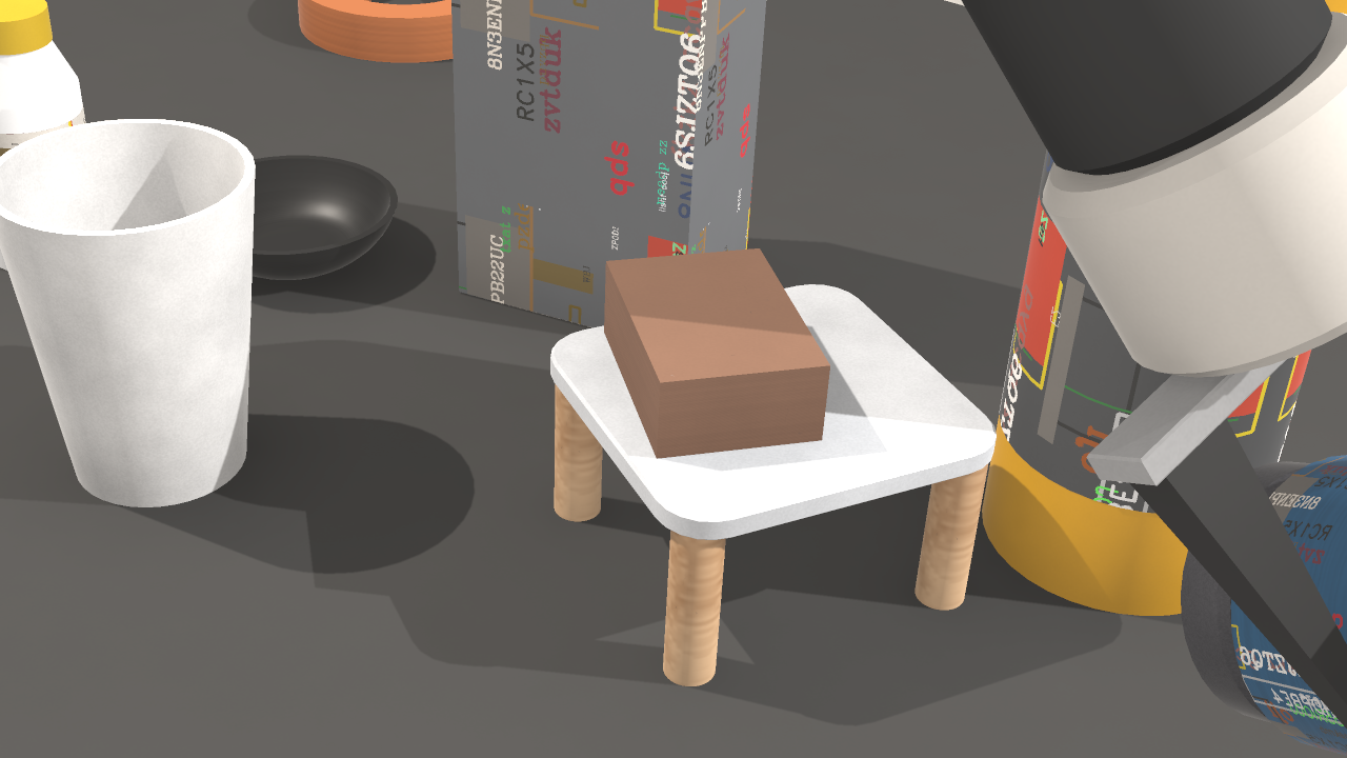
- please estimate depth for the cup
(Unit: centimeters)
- Looks like 50.5 cm.
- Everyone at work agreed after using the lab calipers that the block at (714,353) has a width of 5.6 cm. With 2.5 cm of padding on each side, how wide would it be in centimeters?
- It works out to 10.6 cm.
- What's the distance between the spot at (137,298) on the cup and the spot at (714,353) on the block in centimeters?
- Straight line: 15.7 cm.
